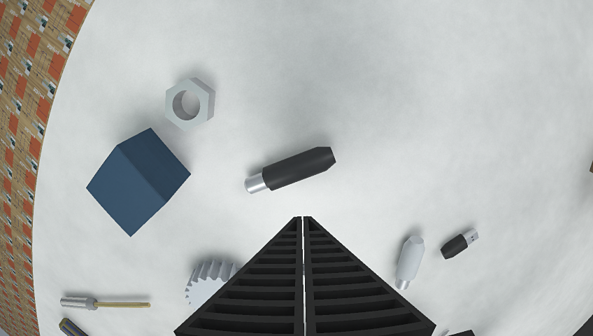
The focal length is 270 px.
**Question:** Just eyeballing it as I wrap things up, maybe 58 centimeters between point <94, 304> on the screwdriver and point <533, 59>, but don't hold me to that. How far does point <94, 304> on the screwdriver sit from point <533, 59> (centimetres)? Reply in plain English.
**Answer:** The 3D distance between point <94, 304> on the screwdriver and point <533, 59> comes to 45.6 centimeters.

